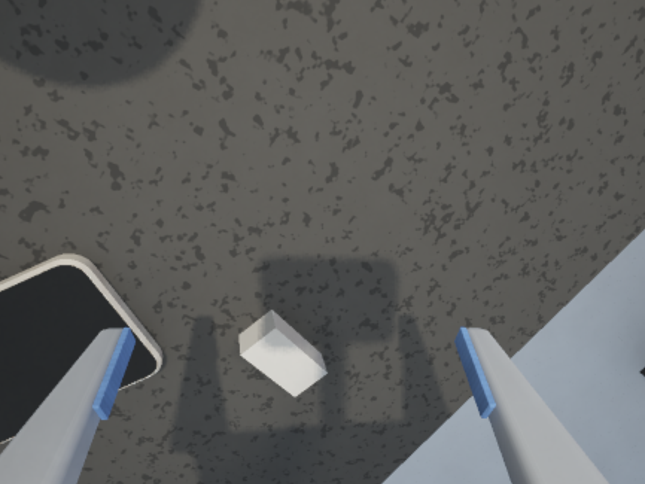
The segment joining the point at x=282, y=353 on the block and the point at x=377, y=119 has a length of 12.4 centimetres.
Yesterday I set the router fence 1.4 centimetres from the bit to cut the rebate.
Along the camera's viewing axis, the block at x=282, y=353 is 20.5 centimetres out.
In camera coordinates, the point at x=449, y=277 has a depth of 22.9 centimetres.
